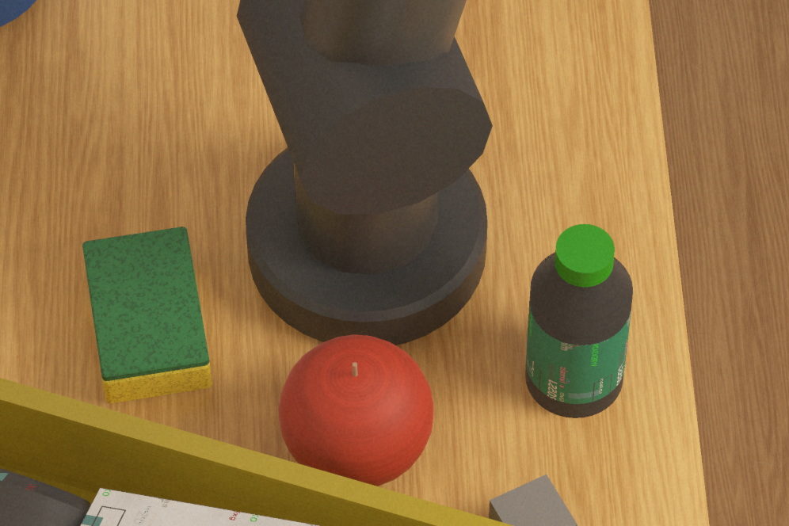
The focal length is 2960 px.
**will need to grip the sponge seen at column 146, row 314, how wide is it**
approximately 0.2 ft

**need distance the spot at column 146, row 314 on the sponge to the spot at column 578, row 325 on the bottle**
approximately 0.8 ft

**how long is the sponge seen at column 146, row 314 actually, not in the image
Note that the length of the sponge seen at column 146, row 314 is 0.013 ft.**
Roughly 0.3 ft. The 0.013 ft figure must have the wrong number or unit.

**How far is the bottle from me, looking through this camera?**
approximately 5 ft

